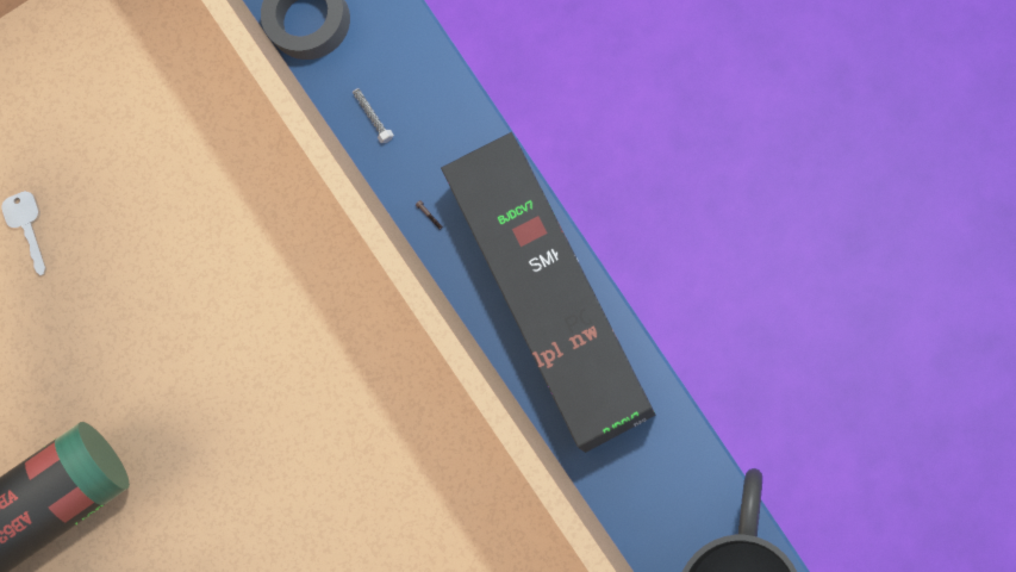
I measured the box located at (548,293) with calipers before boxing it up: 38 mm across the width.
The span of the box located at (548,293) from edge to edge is 38 mm.
